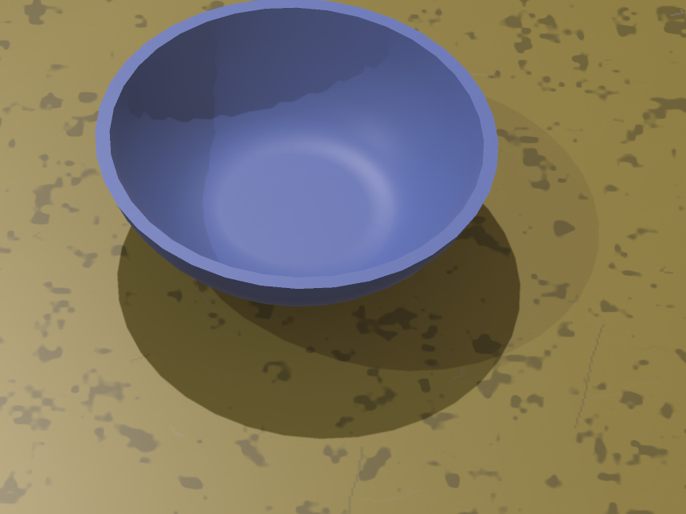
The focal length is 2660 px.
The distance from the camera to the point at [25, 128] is 0.583 metres.
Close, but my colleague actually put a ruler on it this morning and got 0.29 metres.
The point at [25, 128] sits 0.29 metres from the camera.
